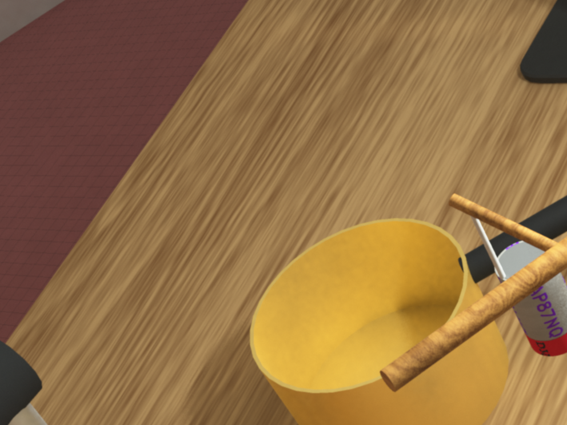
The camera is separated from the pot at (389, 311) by 1.208m.
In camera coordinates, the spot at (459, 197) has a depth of 0.64m.
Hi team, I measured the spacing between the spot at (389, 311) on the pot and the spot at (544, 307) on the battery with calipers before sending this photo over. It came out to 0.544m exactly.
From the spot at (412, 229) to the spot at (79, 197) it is 2.198m.
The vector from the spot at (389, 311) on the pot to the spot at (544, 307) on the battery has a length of 0.544m.
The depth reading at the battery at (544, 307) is 0.667m.
